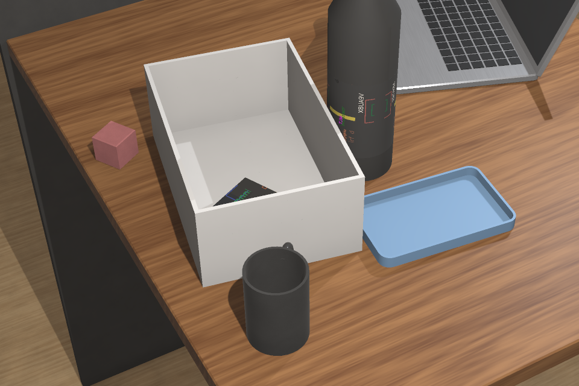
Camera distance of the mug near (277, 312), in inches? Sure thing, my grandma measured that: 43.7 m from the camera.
About 43.7 in, going by the photo. Is 43.7 m a typo?
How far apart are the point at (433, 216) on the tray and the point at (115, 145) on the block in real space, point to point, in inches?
around 16.7 in
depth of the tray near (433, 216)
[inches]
around 51.8 in
